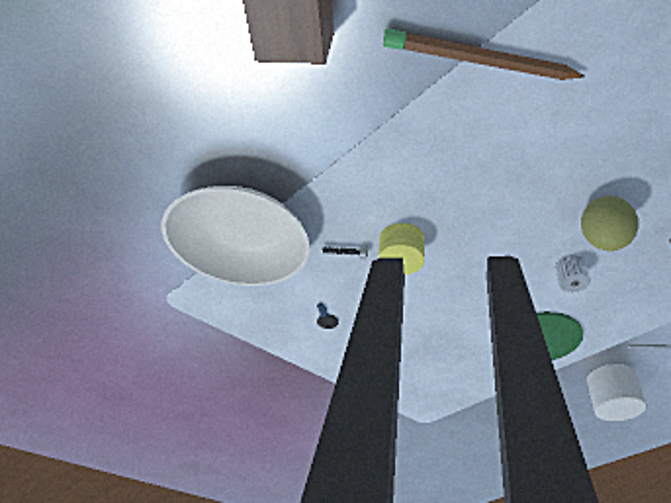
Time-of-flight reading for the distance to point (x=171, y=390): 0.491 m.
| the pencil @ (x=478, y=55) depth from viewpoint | 0.214 m. |
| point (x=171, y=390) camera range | 0.491 m. |
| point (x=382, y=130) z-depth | 0.259 m. |
